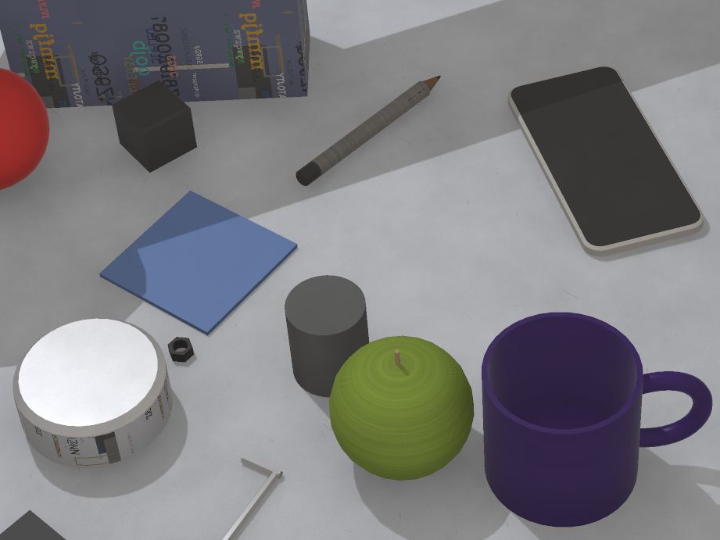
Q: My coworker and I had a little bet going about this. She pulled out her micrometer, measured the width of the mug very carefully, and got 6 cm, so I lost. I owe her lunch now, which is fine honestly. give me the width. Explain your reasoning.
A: Physical size = 6.0 cm (given)
So the width is 6.0 cm.
